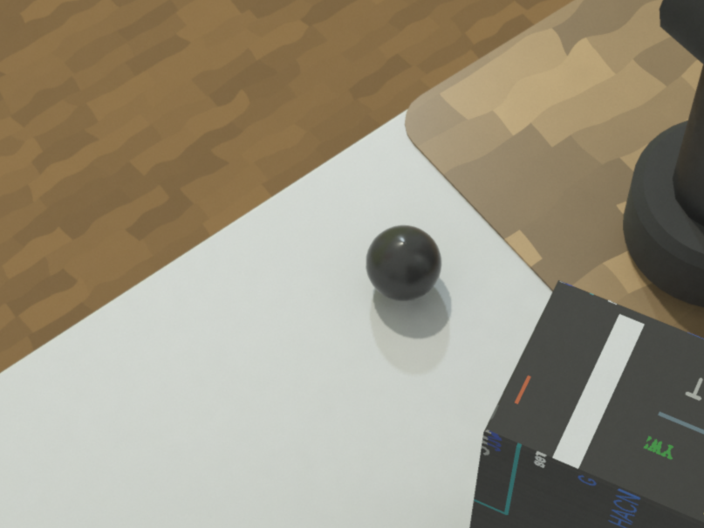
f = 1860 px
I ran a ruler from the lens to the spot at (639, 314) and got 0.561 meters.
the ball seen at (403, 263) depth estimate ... 0.733 meters
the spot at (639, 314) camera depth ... 0.561 meters
